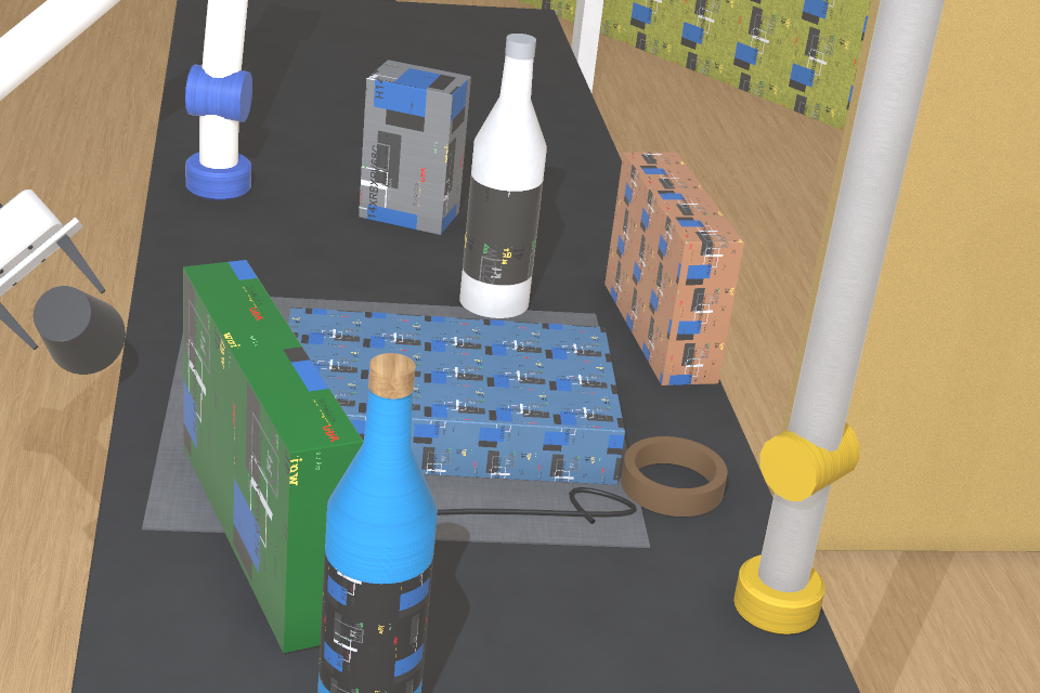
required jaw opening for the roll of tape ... 0.09 m
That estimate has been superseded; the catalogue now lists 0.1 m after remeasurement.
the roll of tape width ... 0.1 m
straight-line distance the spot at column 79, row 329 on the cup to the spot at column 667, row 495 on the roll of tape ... 0.59 m
